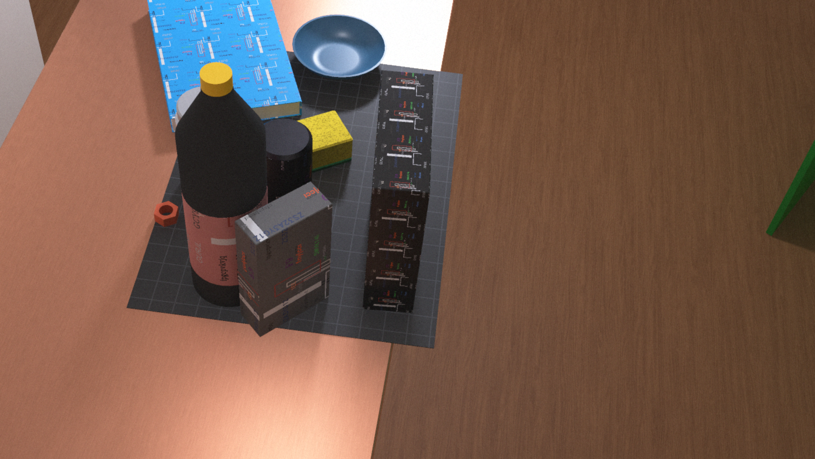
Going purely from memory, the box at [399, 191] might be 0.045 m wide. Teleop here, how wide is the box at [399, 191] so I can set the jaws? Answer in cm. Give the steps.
Depth ≈ 106.5 cm
Edges: (372, 189), (429, 194)
Span in pixels = √((429 - 372)² + (194 - 189)²) = 57 px
Focal length ≈ 1080 px
True span = depth × span in pixels / focal length = 106.5 × 57 / 1080 = 5.6 cm
